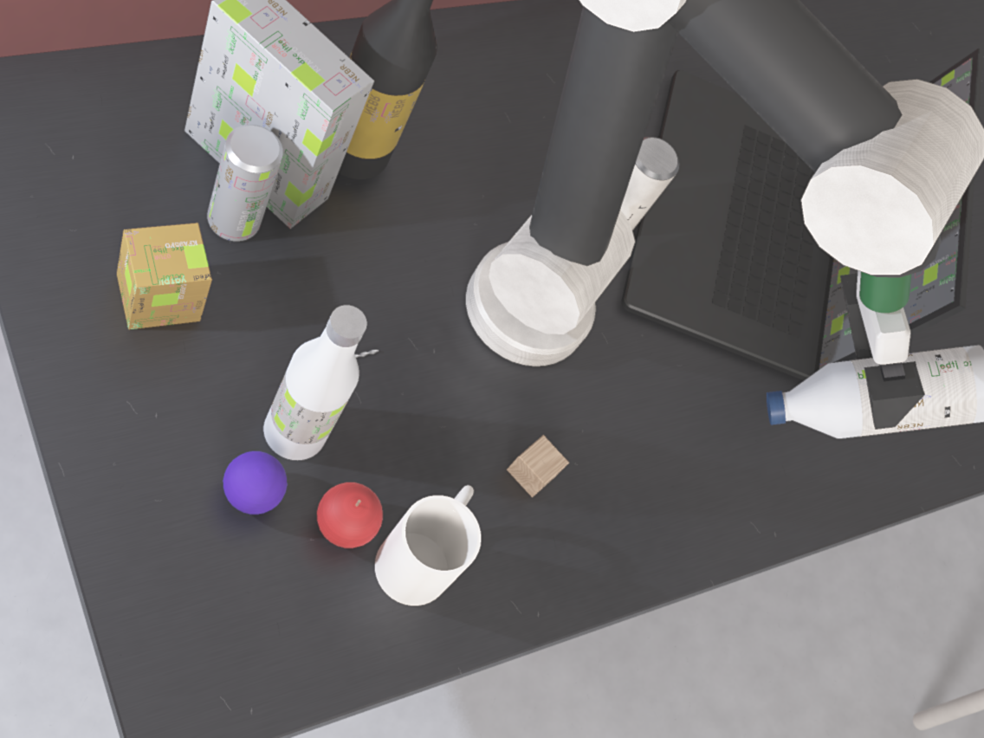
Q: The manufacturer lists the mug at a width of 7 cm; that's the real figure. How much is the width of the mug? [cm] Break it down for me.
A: True size = 7.0 cm (your figure)
So the width is 7.0 cm.
